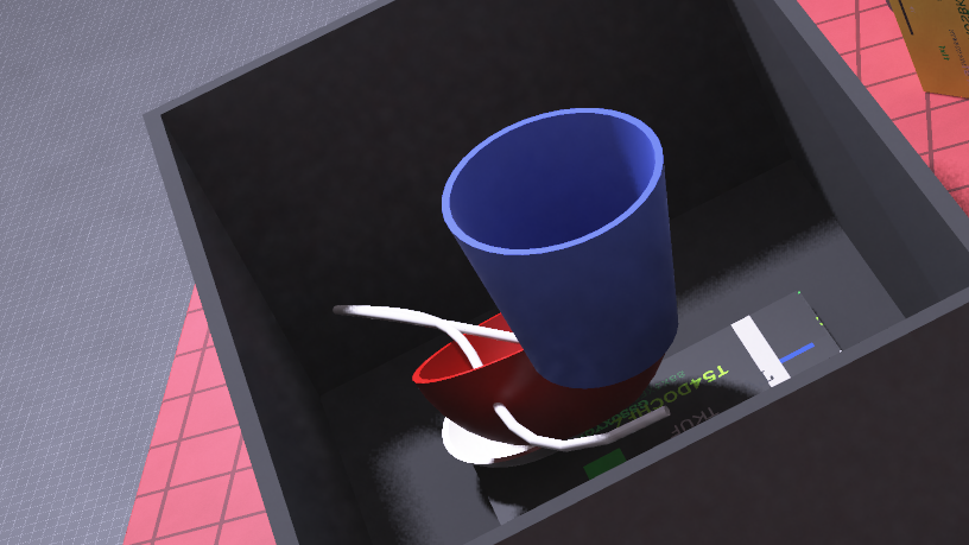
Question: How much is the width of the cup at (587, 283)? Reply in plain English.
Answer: The width of the cup at (587, 283) is 7.5 centimetres.

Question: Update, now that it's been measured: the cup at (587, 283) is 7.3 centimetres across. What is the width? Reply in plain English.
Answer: Edge to edge, the cup at (587, 283) spans 7.3 centimetres.

